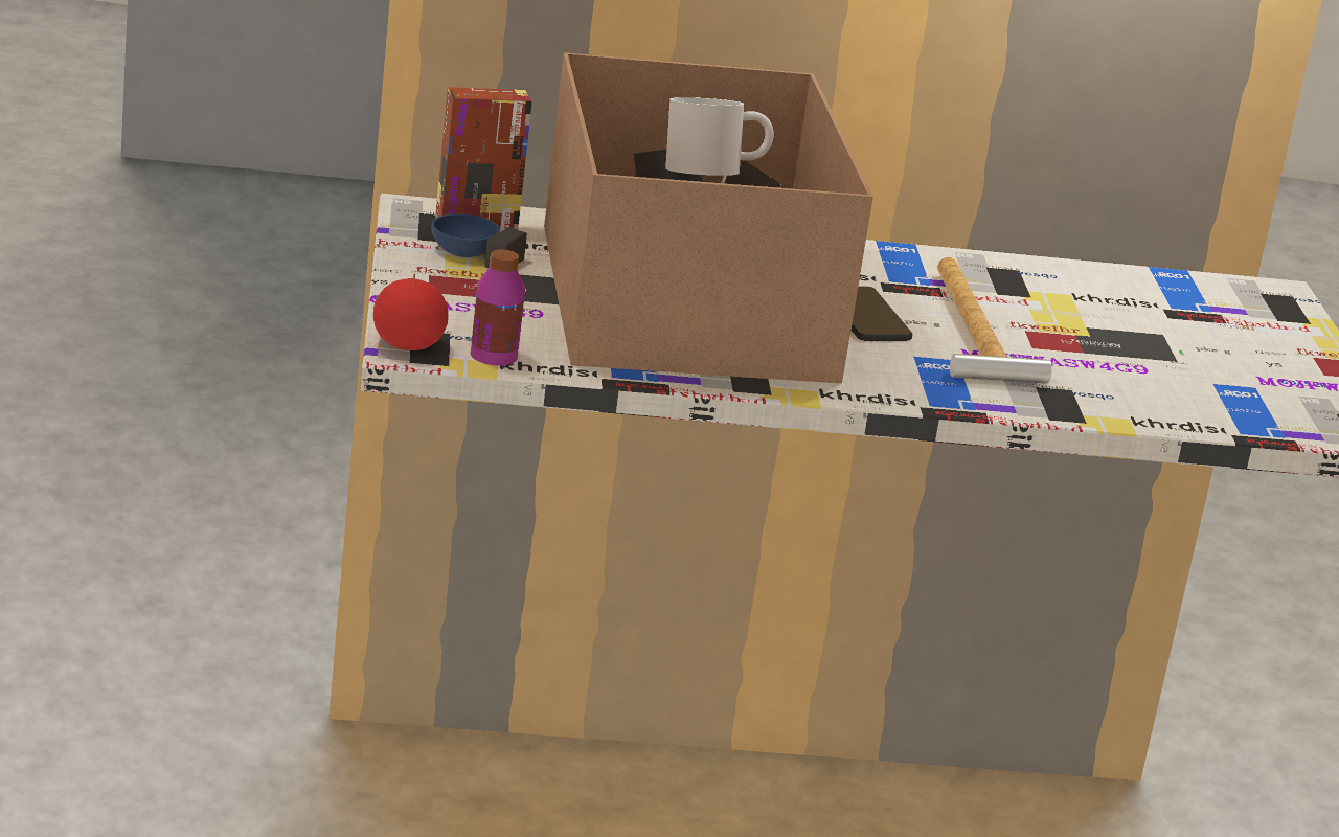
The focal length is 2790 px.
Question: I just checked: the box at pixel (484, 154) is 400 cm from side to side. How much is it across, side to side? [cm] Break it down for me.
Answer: 400 cm can't be right, so I'll go by the picture.
Distance ≈ 326.4 cm
Edge pixels: (442, 154), (524, 162)
Span in the image = √((524 - 442)² + (162 - 154)²) = 82 px
True span = distance · span in the image / focal length = 326.4 · 82 / 2790 = 9.6 cm
